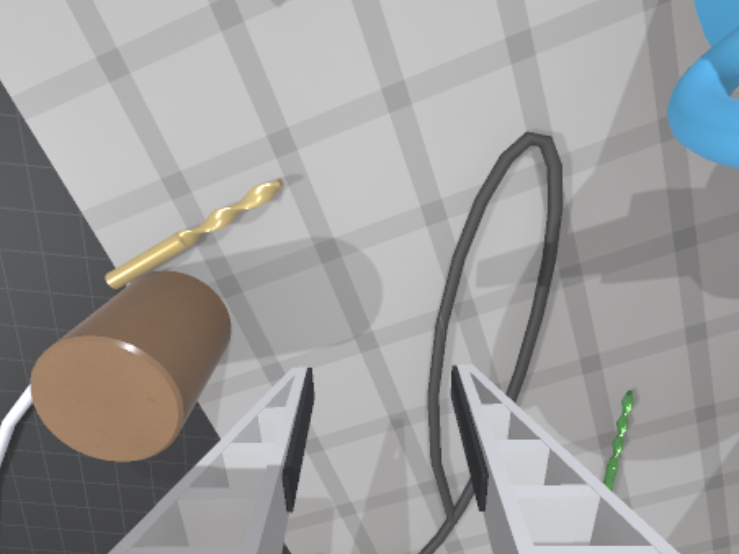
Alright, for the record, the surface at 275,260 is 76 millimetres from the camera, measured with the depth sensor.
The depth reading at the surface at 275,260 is 76 millimetres.
